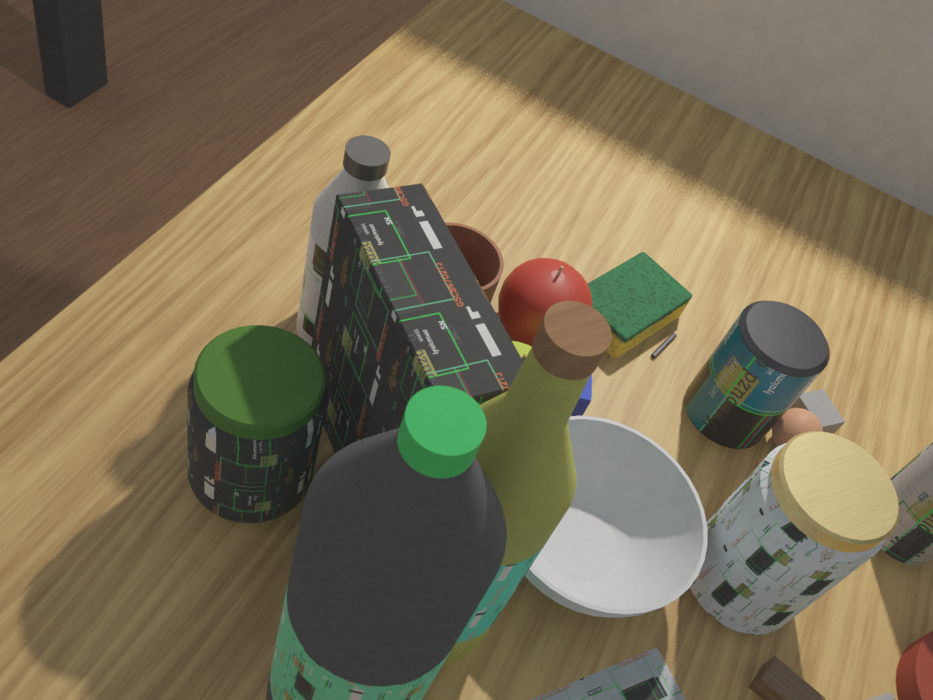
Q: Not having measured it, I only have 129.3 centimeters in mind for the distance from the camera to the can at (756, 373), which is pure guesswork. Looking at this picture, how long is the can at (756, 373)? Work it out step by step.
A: Distance ≈ 73.7 cm
Endpoints: (700, 432), (806, 314)
Span in pixels = √((806 − 700)² + (432 − 314)²) = 159 px
Focal length ≈ 920 px
Physical span = distance × span in pixels ÷ focal length = 73.7 × 159 ÷ 920 = 12.7 cm
